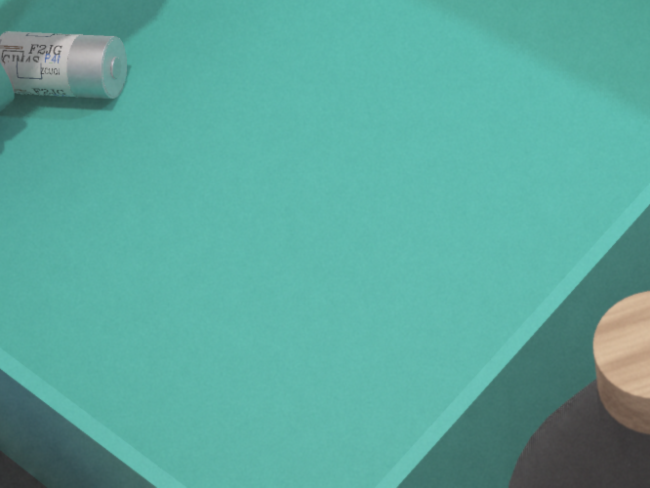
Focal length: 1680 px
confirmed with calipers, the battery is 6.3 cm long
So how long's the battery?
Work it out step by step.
Physical size = 6.3 cm, as given
Answer: 6.3 cm
